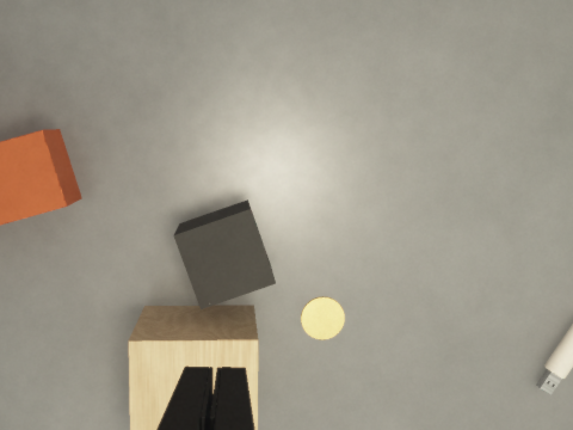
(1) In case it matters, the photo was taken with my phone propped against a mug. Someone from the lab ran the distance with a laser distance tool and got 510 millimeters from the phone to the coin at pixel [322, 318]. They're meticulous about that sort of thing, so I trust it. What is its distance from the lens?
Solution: 510 millimeters
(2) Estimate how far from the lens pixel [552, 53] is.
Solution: about 499 millimeters
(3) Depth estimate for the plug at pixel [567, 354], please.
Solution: about 516 millimeters
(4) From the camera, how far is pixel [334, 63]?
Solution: about 487 millimeters
